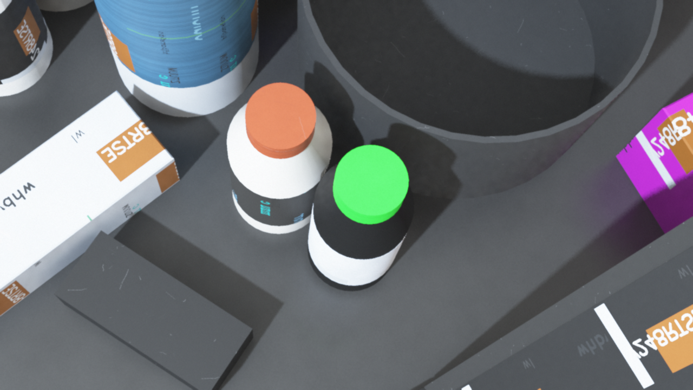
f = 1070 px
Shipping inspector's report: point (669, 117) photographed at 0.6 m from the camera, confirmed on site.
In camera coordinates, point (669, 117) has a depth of 0.6 m.
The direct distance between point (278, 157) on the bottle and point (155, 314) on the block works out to 0.126 m.
